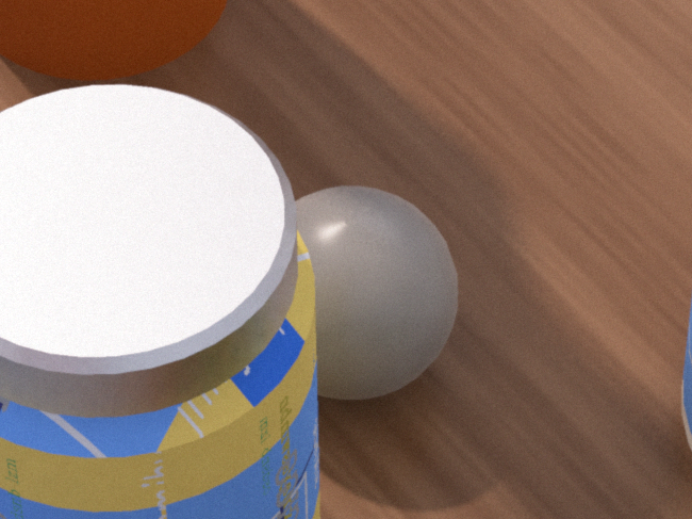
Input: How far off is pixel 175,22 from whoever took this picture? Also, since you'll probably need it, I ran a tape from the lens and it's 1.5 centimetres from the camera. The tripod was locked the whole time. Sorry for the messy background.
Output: About 72.6 centimetres, going by the photo. Is 1.5 centimetres a typo?
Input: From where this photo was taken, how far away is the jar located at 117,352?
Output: ~52.2 centimetres
